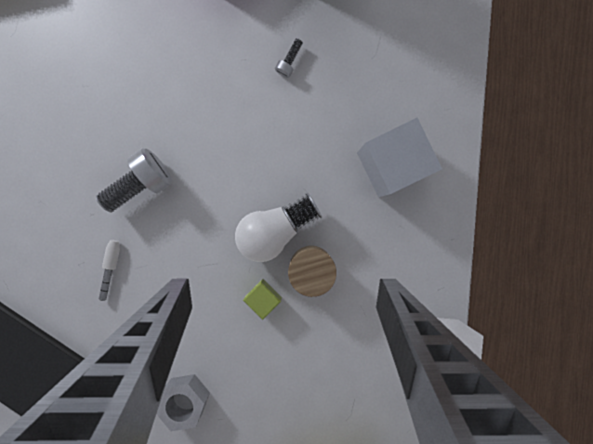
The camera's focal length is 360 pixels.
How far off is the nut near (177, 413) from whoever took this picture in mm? 328 mm
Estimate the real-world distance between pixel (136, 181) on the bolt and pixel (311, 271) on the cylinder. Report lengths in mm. 167 mm
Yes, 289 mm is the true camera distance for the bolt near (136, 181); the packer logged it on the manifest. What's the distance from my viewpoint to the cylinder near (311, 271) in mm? 282 mm
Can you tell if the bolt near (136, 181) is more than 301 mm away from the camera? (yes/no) no
